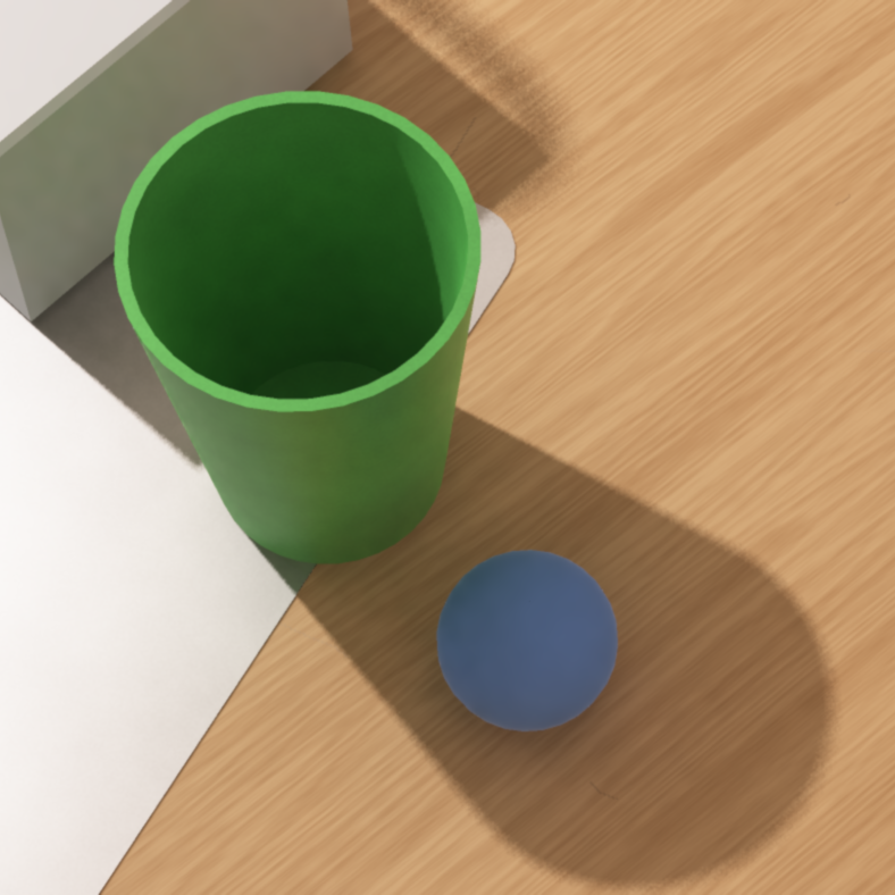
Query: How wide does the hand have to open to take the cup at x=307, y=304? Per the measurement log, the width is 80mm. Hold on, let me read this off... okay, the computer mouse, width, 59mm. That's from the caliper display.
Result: 80mm.
